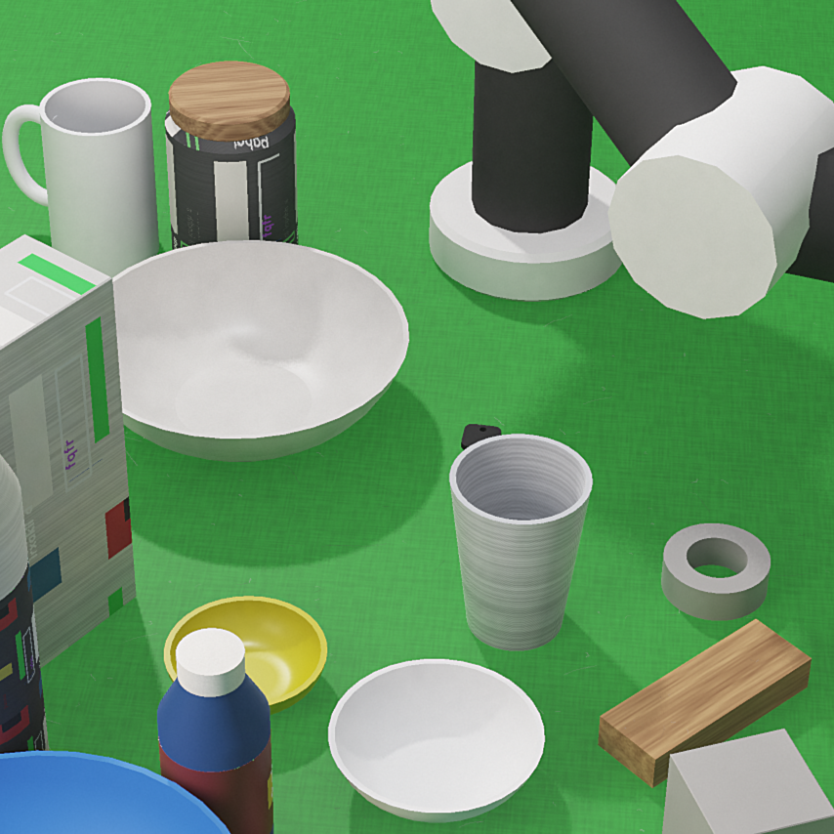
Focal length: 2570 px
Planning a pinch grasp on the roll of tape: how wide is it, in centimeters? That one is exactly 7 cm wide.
7
